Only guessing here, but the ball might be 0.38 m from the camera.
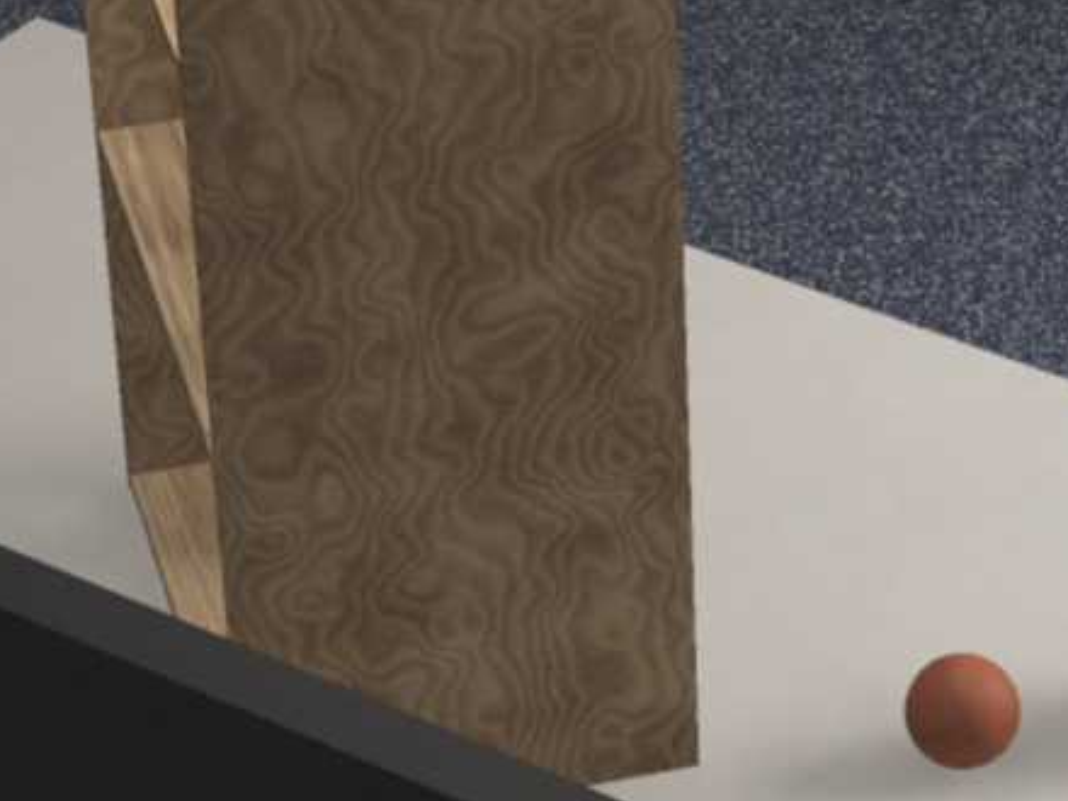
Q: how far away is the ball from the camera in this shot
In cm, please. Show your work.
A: Physical size ~ 4.1 cm
Edge pixels: (906, 711), (1018, 711)
Size in pixels = 1018 - 906 = 112 px
Focal length ~ 5610 px
Distance from the camera = focal length * physical size / size in pixels = 5610 * 4.1 / 112 = 205.4 cm
